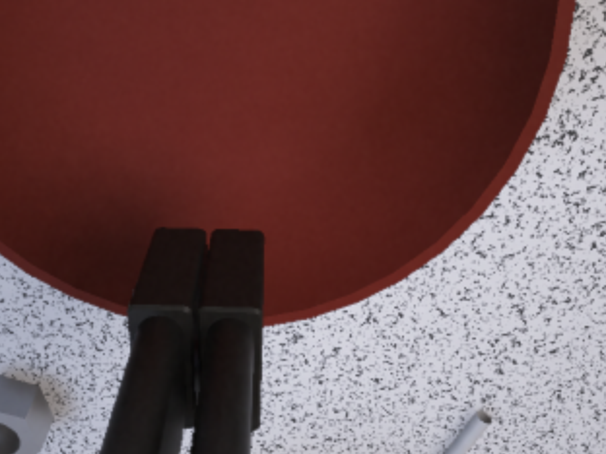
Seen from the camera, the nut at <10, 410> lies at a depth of 18 cm.
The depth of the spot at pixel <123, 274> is 14 cm.
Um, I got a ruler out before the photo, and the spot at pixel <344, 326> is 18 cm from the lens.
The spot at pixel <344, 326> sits 18 cm from the camera.
